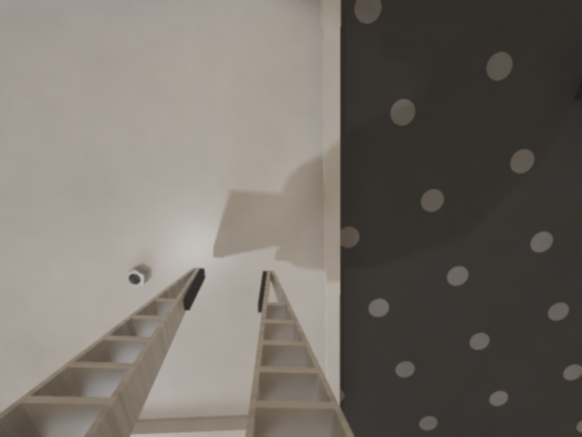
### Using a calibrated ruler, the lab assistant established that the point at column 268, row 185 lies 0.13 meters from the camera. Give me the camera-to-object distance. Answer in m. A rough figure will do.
0.13 meters.

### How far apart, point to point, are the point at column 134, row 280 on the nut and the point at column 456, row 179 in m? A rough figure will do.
~0.19 meters.

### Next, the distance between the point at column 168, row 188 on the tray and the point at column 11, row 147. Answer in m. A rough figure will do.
~0.08 meters.

